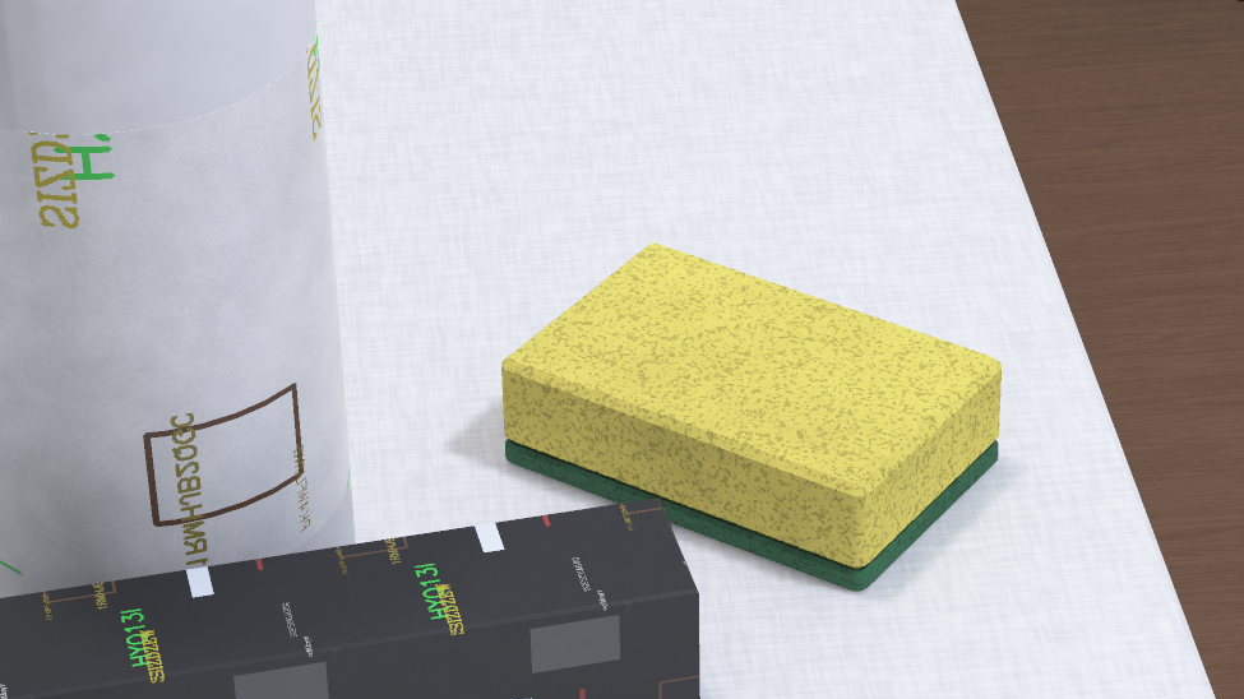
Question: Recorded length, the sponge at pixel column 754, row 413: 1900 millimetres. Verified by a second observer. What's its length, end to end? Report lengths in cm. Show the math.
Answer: 1900 millimetres can't be right, so I'll go by the picture.
Depth ≈ 93.0 cm
Endpoints: (528, 340), (967, 488)
Span in the image = sqrt((967 - 528)^2 + (488 - 340)^2) = 463 px
Focal length ≈ 3830 px
Real span = depth * span in the image / focal length = 93.0 * 463 / 3830 = 11.2 cm
